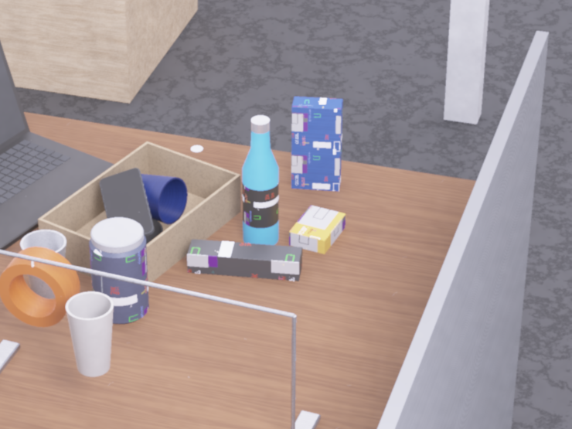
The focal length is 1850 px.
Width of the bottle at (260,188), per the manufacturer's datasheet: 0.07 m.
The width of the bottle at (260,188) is 0.07 m.
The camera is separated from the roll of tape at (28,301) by 3.31 m.
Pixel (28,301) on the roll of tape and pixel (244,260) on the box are 0.51 m apart.
